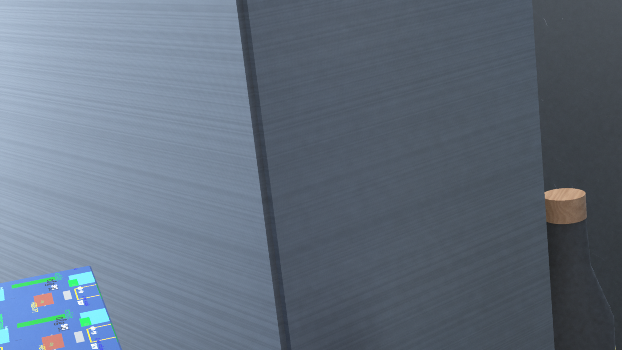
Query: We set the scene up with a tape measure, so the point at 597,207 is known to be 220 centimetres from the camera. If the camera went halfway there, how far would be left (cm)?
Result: 110
